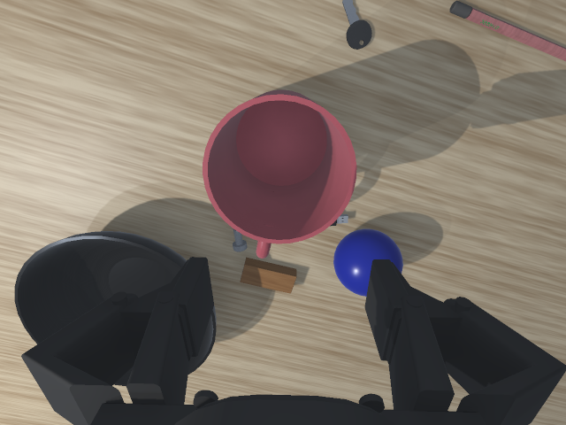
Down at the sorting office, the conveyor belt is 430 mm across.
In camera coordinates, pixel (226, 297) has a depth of 353 mm.
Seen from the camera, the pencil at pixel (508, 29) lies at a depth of 231 mm.
